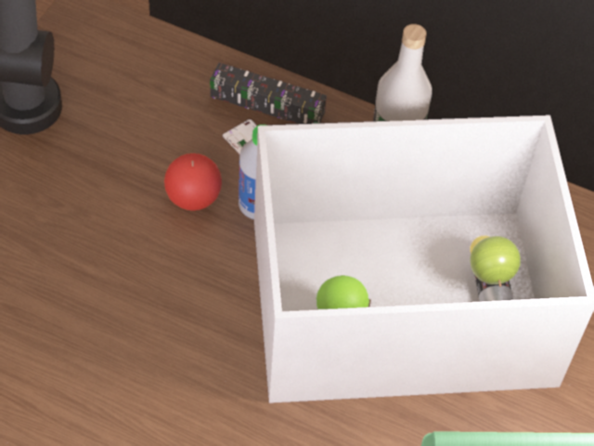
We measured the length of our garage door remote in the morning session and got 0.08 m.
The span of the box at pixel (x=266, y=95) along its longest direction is 0.2 m.
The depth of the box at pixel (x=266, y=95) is 2.1 m.
